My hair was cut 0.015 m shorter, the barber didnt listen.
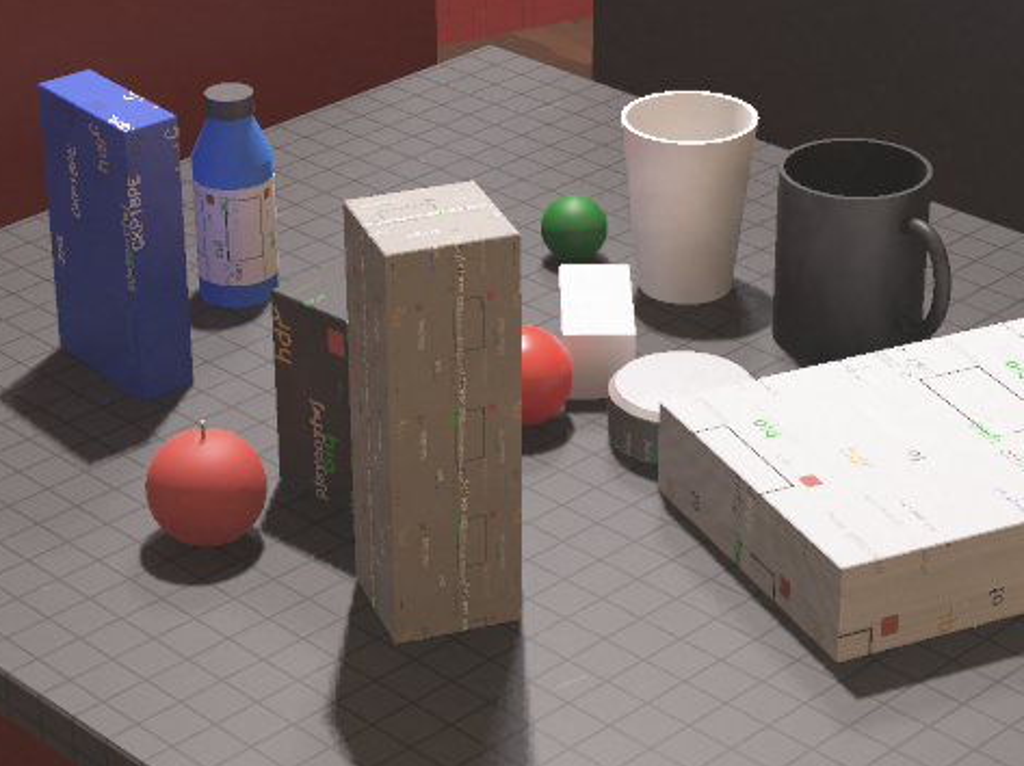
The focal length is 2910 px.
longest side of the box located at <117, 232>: 0.19 m
